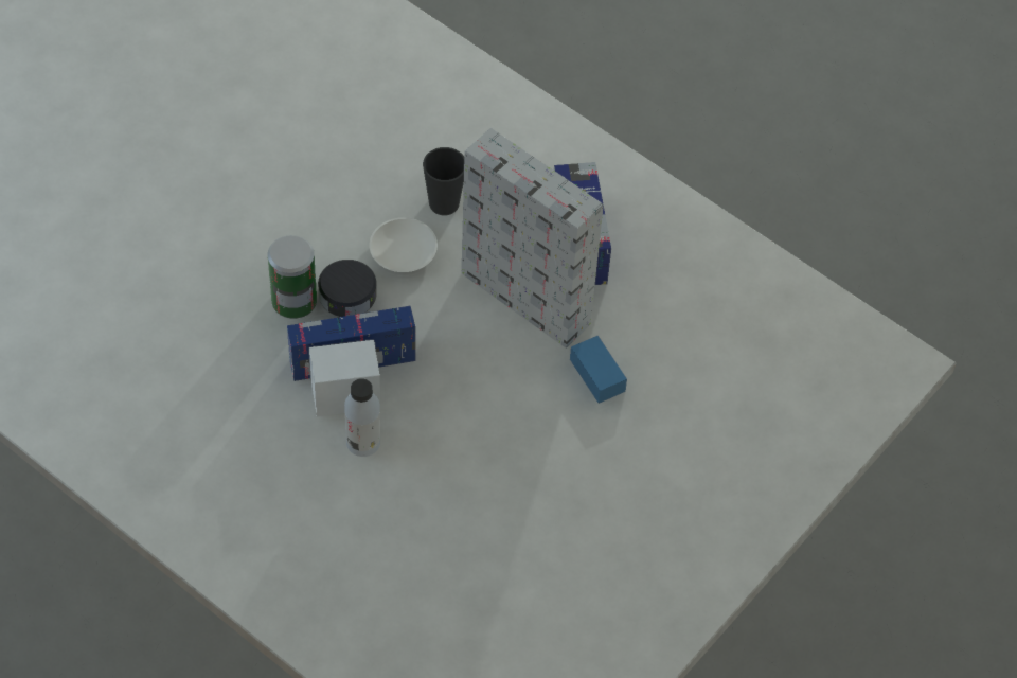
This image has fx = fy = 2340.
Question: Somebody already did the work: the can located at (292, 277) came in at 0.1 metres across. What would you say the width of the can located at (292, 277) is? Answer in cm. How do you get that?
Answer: Actual size = 10.0 cm (given)
There's nothing to calculate: the width is 10.0 cm.
